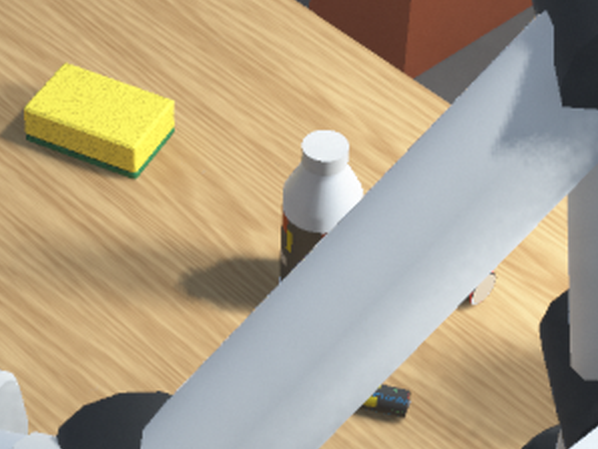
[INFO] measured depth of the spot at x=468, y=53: 281.4 centimeters
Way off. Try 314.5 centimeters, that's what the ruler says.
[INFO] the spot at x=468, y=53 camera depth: 314.5 centimeters
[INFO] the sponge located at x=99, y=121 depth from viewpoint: 162.6 centimeters
